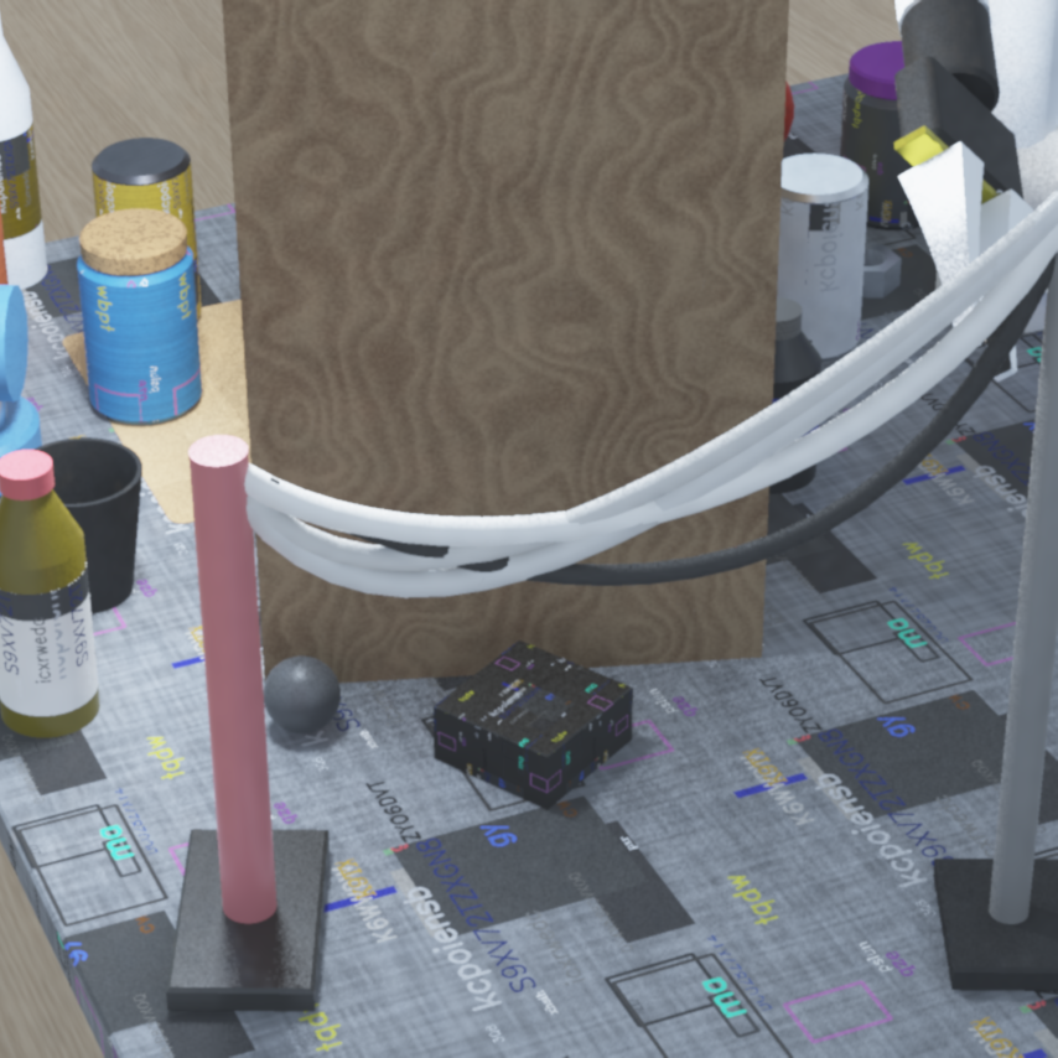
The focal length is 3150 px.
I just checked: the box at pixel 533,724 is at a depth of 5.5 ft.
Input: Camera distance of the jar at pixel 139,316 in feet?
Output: 6.5
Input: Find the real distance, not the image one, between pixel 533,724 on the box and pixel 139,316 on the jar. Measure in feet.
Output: 1.5
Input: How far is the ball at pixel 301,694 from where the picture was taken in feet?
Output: 5.6
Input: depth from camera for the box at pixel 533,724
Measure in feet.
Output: 5.5
